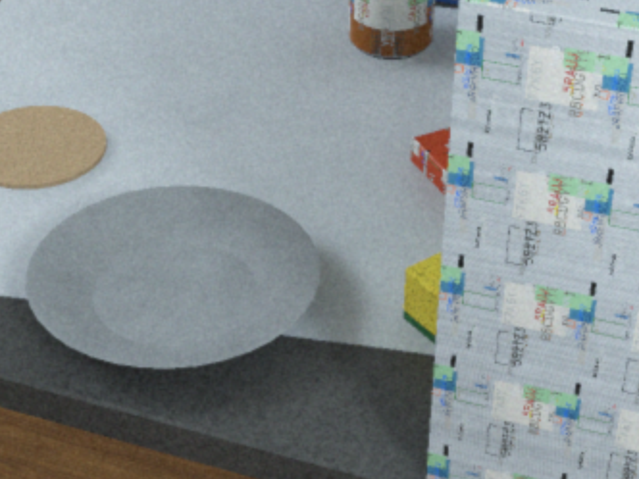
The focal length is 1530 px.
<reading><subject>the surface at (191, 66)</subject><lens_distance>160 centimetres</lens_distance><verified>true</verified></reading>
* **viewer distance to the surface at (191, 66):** 160 centimetres.
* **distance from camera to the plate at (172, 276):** 131 centimetres.
